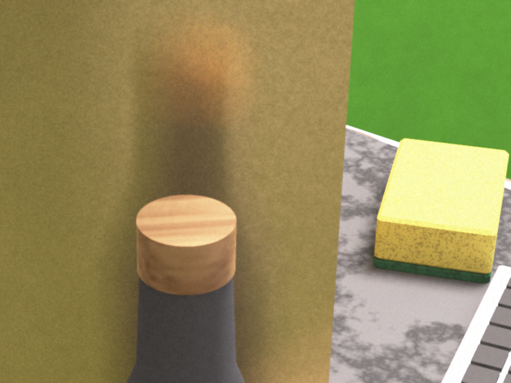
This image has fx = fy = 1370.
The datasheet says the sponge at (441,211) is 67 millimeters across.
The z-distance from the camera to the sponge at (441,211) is 792 millimeters.
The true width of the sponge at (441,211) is 67 millimeters.
